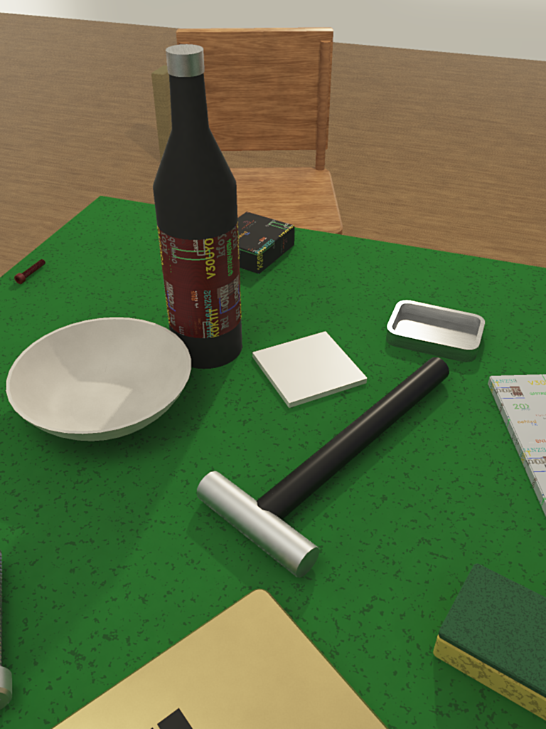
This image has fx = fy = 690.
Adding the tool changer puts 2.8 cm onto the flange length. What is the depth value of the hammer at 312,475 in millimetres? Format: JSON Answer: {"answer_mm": 568}
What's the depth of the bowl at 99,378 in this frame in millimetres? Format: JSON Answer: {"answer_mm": 695}
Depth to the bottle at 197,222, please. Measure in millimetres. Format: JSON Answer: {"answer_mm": 608}
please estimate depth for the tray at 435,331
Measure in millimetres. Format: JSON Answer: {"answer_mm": 759}
